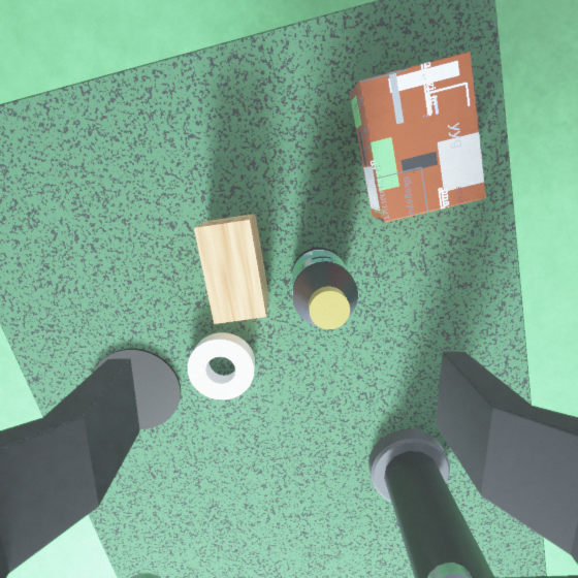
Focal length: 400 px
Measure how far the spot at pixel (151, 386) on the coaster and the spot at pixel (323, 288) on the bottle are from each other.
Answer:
25.1 cm
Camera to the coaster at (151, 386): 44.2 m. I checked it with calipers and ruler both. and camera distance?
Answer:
I think there's been a mix-up: it looks like 44.2 cm, not 44.2 m.
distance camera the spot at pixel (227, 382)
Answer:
42.5 cm
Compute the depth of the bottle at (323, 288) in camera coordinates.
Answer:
30.2 cm
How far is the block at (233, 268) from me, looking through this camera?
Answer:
34.9 cm
